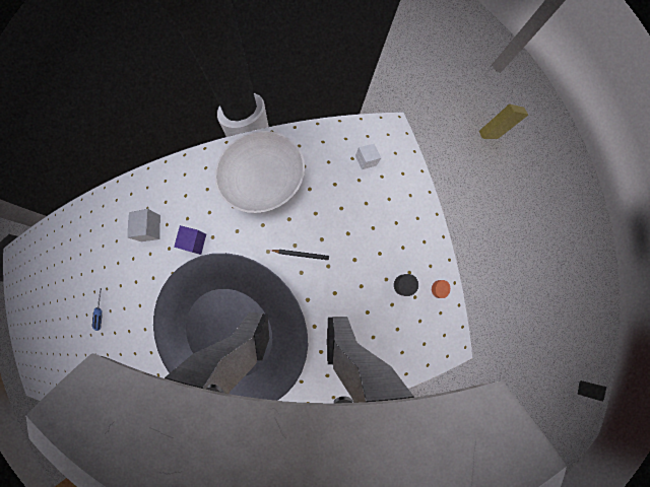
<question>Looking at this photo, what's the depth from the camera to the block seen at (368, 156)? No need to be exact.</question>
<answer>Somewhere near 0.36 metres.</answer>
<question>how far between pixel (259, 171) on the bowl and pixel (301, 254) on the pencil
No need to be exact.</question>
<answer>About 0.15 metres.</answer>
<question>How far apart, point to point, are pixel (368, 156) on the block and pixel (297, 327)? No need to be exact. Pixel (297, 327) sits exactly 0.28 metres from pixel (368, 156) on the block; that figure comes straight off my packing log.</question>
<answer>The answer is 0.28 metres.</answer>
